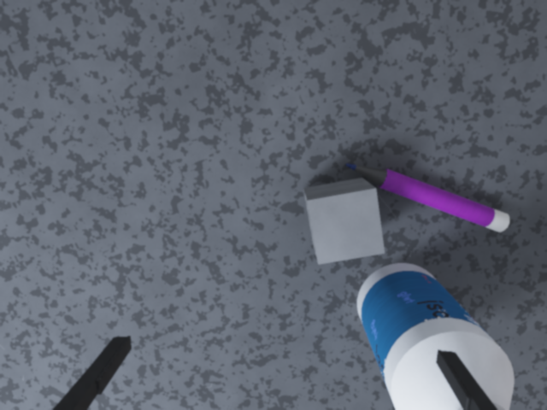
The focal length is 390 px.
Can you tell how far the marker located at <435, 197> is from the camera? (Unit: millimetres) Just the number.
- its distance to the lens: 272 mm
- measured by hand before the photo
272
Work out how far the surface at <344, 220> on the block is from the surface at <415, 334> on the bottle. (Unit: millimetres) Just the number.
76
